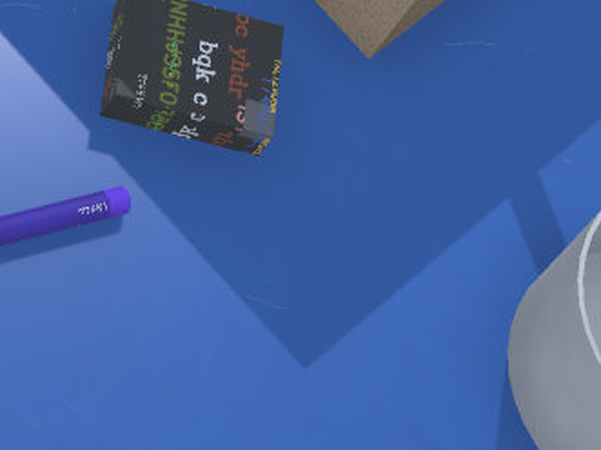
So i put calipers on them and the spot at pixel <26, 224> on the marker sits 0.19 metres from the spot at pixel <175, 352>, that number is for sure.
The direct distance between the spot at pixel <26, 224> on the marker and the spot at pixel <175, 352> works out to 0.19 metres.
